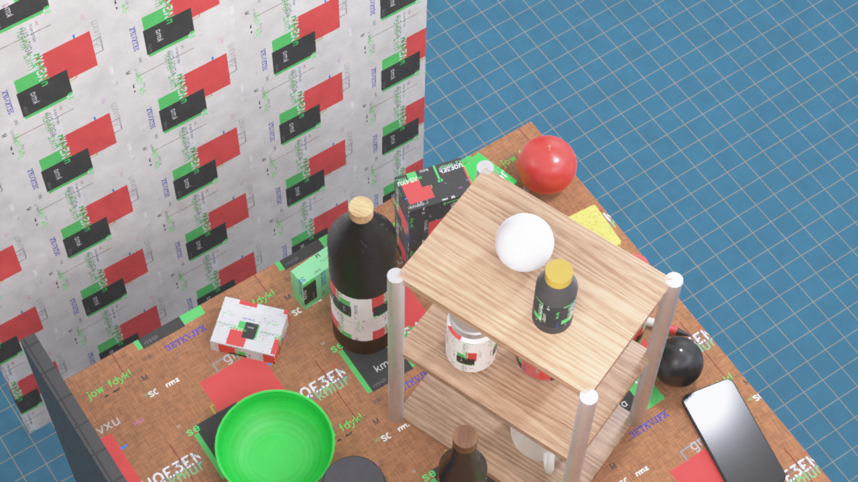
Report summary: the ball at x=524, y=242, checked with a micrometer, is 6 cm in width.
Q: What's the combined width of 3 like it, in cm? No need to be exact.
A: 18 cm.
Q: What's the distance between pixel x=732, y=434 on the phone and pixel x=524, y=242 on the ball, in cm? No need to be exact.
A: 49 cm.
